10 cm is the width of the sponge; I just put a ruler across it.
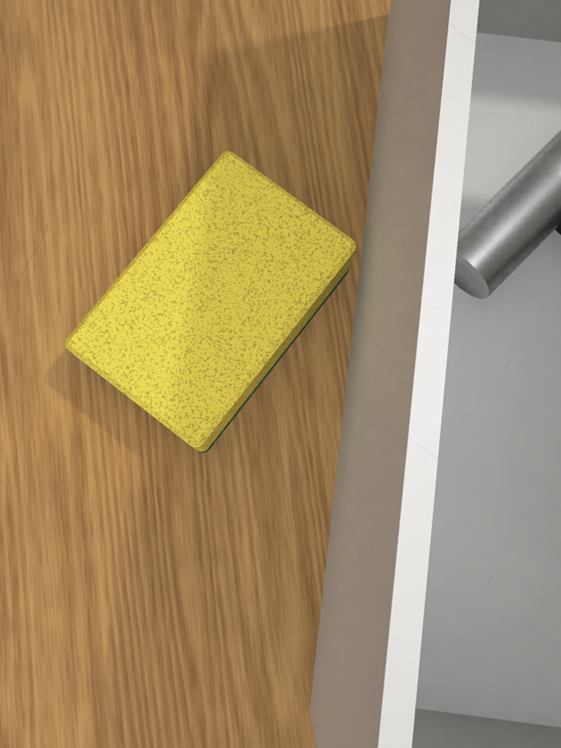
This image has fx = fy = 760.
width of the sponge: 10 cm.
